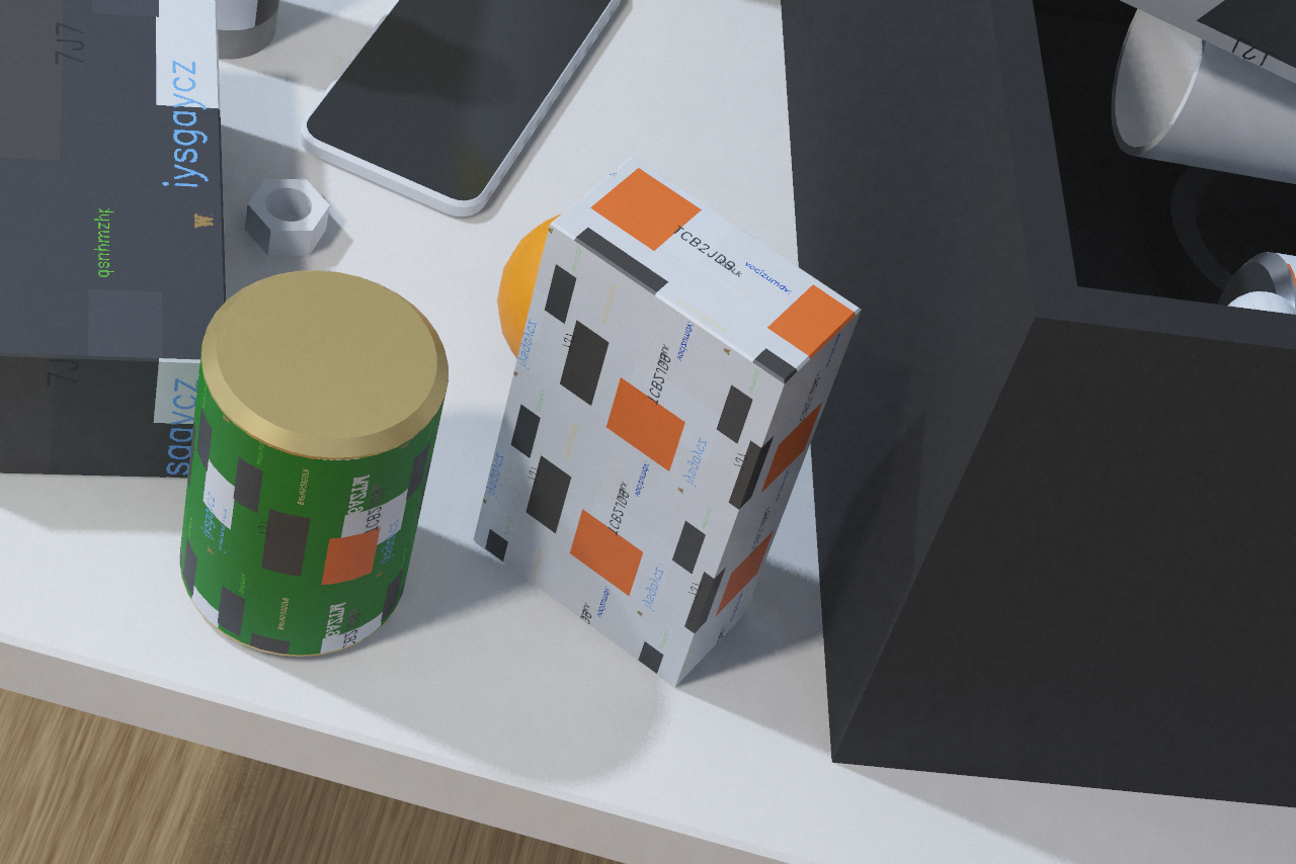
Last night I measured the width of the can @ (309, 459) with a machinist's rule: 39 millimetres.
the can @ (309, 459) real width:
39 millimetres
